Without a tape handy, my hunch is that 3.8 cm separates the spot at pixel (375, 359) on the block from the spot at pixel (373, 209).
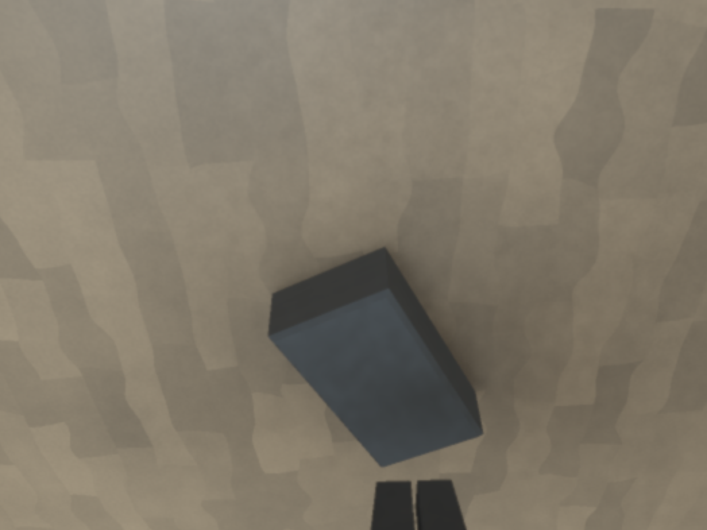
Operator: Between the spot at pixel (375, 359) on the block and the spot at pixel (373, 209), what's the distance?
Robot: About 3.4 cm.
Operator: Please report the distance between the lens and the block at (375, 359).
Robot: About 16 cm.
